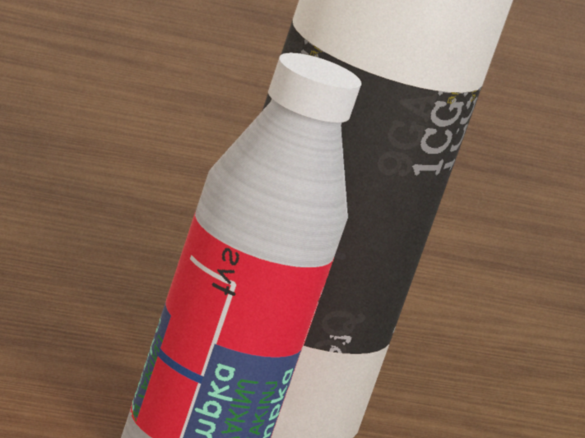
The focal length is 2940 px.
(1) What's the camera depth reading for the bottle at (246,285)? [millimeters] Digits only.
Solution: 1026
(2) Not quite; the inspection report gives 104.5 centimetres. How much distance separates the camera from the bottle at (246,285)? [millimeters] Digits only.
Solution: 1045
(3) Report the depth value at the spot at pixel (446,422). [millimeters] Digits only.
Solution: 1218
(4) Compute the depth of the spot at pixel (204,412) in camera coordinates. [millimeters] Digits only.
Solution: 1061
